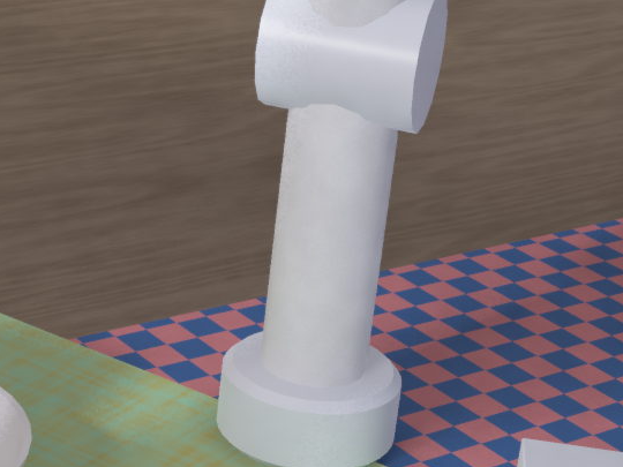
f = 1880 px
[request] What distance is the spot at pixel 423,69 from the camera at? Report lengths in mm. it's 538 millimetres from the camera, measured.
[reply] 538 millimetres
